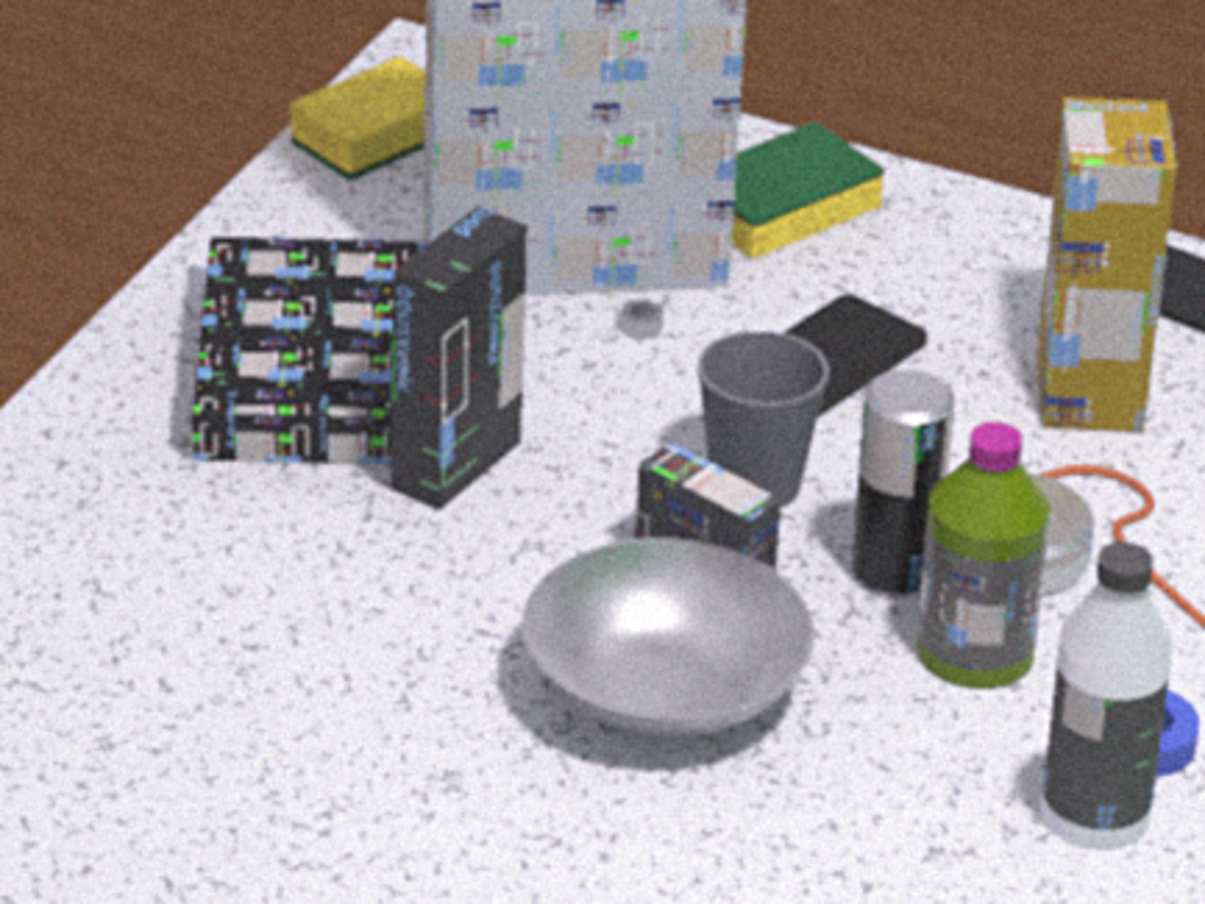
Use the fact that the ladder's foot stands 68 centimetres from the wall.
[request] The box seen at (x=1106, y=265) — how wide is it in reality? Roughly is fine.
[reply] roughly 7 centimetres
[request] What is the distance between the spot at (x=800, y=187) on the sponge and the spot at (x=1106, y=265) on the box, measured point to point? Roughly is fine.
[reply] Close to 30 centimetres.
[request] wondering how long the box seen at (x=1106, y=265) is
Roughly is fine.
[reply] Looks like 21 centimetres.
